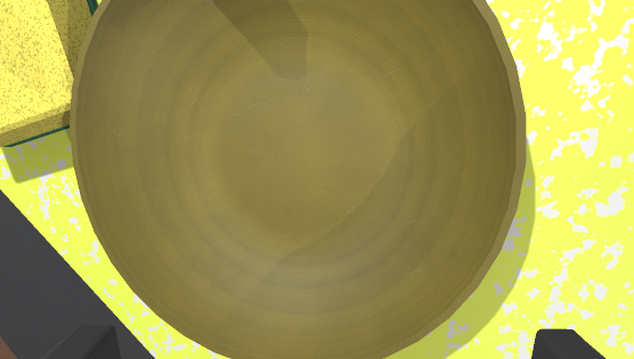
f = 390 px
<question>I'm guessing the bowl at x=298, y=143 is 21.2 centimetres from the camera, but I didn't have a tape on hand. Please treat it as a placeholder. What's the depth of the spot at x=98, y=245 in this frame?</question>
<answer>Estimated at 22.7 centimetres.</answer>
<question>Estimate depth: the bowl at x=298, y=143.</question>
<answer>Maybe 18.6 centimetres.</answer>
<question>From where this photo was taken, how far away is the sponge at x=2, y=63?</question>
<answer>The sponge at x=2, y=63 sits about 18.1 centimetres away.</answer>
